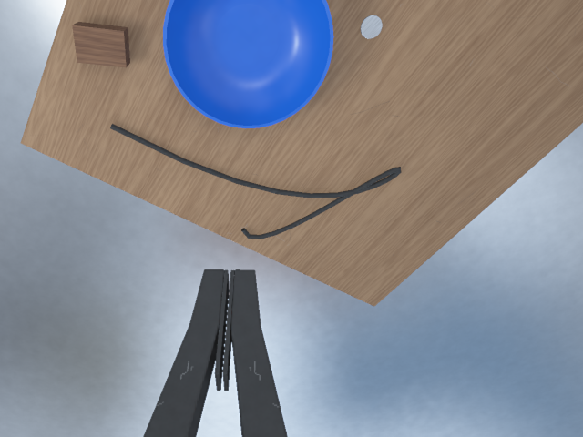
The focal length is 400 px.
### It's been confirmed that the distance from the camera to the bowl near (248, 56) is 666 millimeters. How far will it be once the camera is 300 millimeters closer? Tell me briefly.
That would be 366 millimeters.

